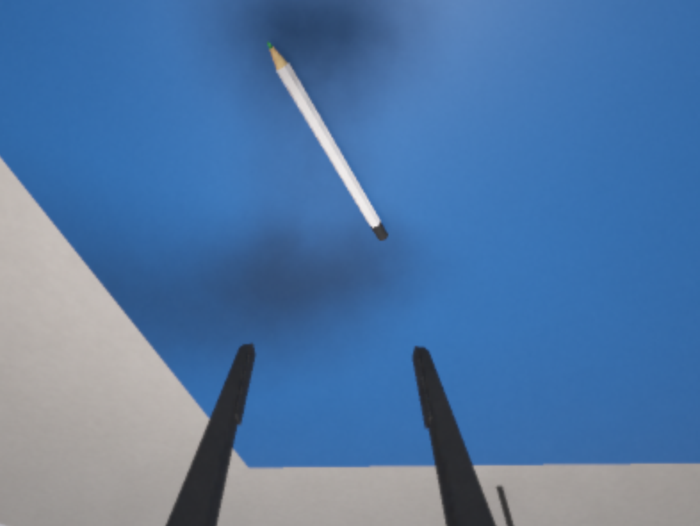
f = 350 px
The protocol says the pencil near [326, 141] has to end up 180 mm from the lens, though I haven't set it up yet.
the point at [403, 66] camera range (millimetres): 155
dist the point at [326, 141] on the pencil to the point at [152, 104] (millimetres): 91
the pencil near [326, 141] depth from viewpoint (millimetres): 172
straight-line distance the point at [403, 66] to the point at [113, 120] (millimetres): 151
